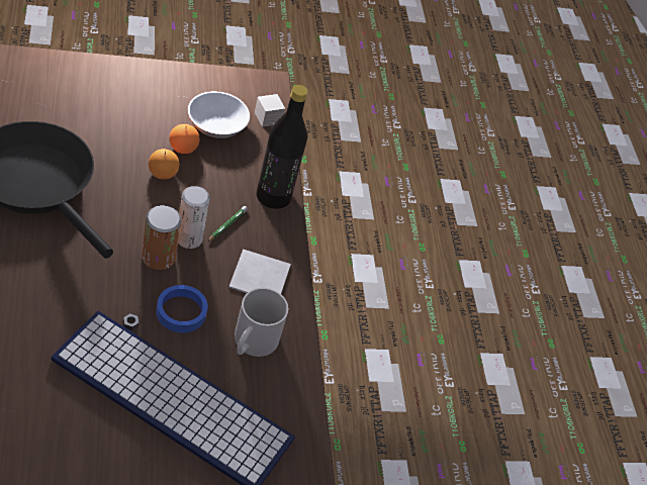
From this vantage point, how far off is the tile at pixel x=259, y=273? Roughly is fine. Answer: 2 meters.
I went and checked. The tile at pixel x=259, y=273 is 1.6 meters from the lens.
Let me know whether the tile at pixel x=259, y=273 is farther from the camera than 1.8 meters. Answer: Nope.
